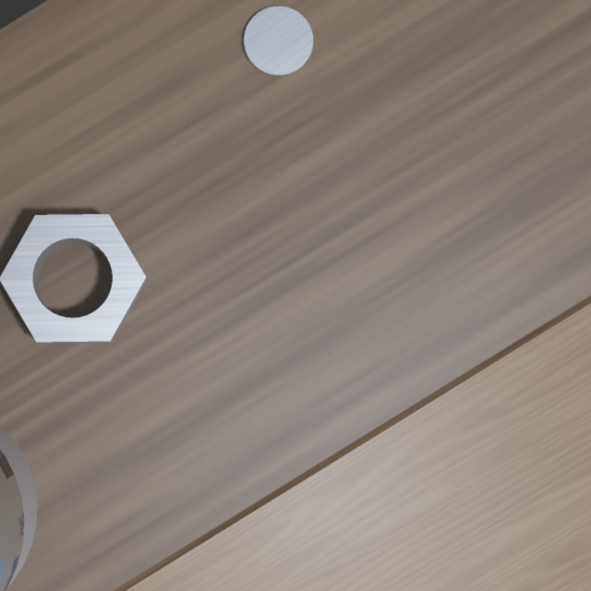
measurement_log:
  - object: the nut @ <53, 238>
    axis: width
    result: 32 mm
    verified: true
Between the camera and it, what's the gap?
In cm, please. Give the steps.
True span = 3.2 cm (from the question)
Edge pixels: (18, 311), (128, 246)
Span in pixels = sqrt((128 - 18)**2 + (311 - 246)**2) = 128 px
Focal length ~ 1560 px
Depth = focal length * true span / span in pixels = 1560 * 3.2 / 128 = 39.0 cm
